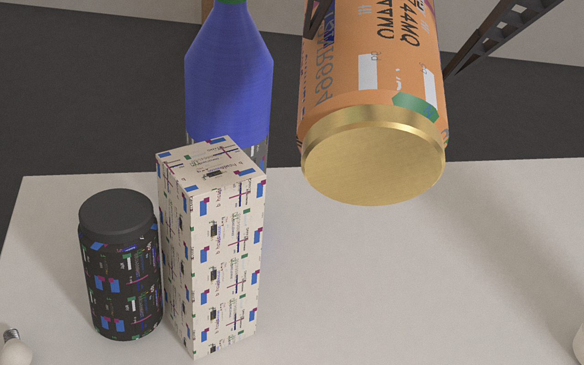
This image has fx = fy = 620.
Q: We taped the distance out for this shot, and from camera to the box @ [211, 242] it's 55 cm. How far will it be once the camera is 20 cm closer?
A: That comes to 35 cm.
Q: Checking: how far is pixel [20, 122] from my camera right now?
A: The camera is 238 cm from pixel [20, 122].
